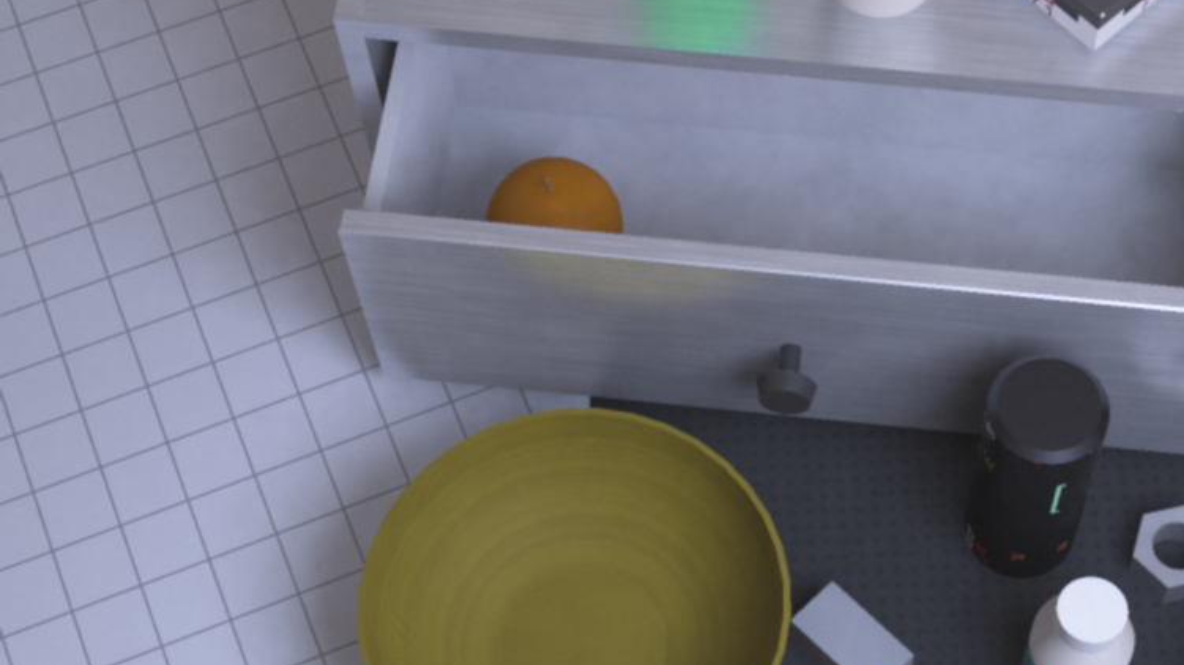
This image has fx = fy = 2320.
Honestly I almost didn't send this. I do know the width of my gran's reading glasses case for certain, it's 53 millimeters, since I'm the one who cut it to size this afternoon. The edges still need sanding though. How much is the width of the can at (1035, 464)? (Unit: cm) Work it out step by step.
Depth ≈ 101.8 cm
Edge pixels: (977, 452), (1092, 480)
Span in pixels = sqrt((1092 - 977)^2 + (480 - 452)^2) = 118 px
Actual span = depth * span in pixels / focal length = 101.8 * 118 / 2320 = 5.2 cm
